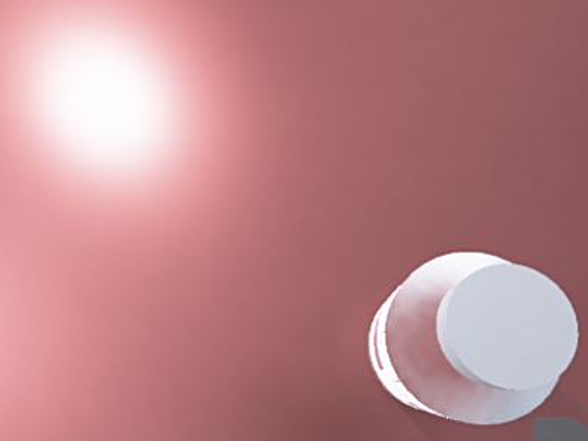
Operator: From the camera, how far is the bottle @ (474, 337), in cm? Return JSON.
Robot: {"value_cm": 15.1}
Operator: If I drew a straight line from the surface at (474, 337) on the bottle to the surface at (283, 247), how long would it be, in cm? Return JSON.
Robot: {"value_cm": 13.7}
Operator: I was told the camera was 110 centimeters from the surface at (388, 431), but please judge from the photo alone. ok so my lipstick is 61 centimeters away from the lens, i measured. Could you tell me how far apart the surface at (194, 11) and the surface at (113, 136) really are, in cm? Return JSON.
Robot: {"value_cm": 8}
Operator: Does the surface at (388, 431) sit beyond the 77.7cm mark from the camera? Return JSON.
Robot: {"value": false}
